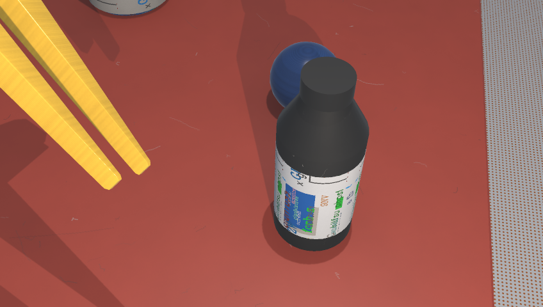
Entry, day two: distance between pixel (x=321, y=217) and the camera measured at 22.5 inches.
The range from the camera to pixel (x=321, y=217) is 22.5 inches.
